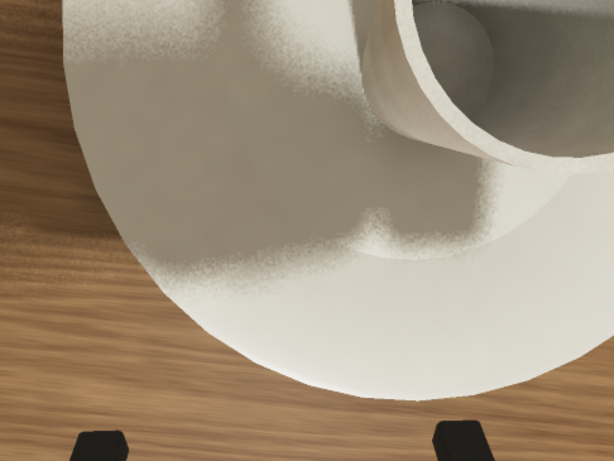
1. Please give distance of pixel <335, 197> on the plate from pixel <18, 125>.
115 mm
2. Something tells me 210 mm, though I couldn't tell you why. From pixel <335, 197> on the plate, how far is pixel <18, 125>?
115 mm
